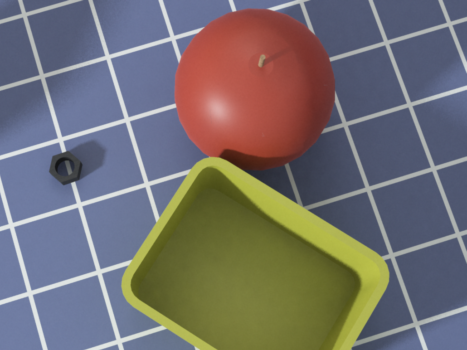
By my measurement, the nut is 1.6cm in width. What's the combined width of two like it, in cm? 3.2
